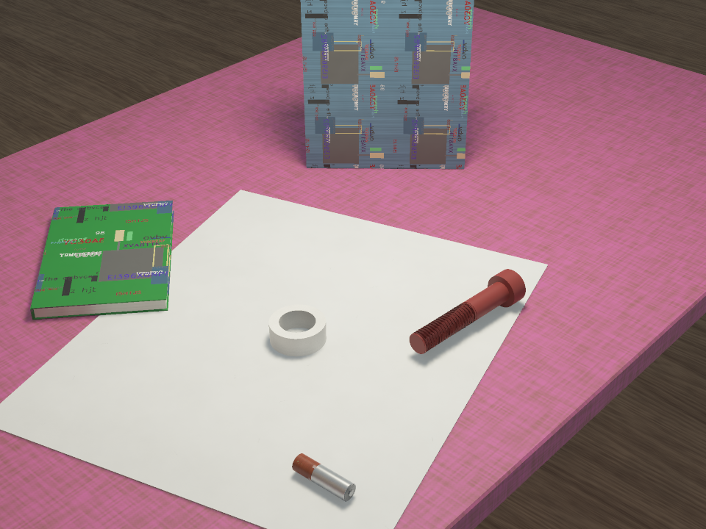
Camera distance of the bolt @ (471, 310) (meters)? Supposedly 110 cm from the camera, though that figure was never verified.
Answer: About 0.927 m.
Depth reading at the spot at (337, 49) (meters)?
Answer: About 1.11 m.
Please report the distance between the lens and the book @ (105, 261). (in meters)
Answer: About 1.012 m.
